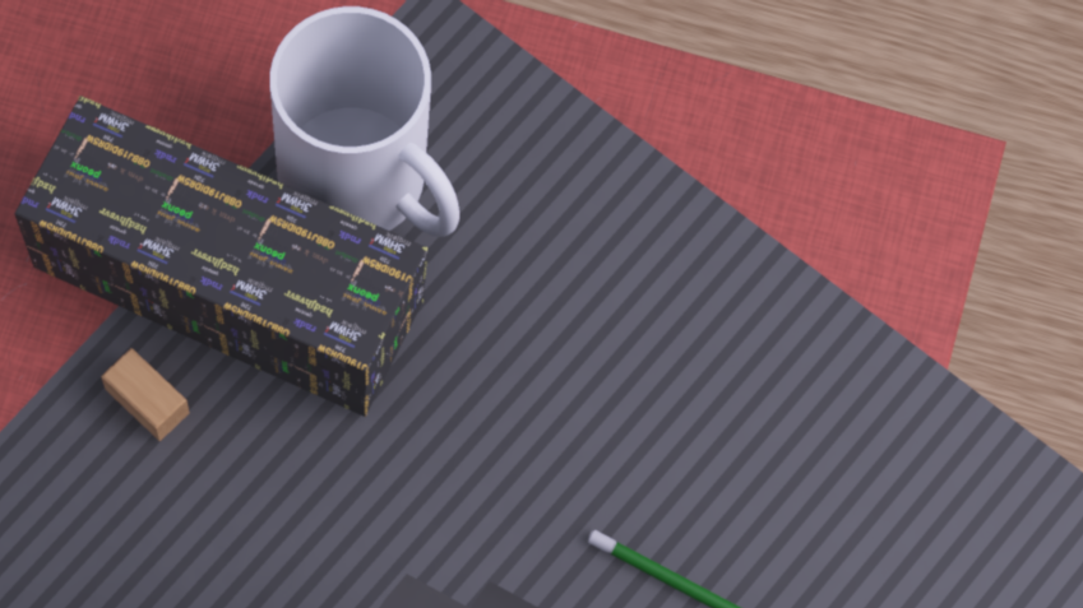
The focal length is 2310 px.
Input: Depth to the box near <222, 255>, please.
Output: 1.138 m.
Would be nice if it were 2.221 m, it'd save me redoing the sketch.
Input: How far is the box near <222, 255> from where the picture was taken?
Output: 1.138 m.
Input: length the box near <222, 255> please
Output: 0.201 m.
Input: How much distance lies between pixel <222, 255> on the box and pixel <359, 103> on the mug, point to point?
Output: 0.147 m.
